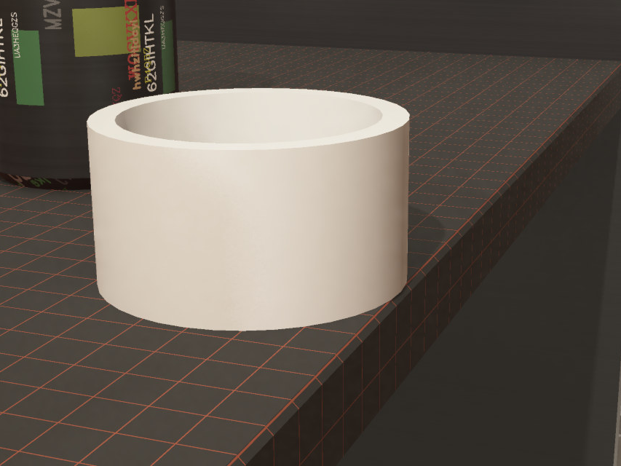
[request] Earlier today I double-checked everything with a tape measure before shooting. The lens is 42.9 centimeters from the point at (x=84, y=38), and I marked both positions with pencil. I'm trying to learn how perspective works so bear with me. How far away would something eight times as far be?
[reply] That would be 343.2 centimeters.
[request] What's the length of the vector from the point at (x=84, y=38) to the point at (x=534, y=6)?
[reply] It comes to 41.3 centimeters.
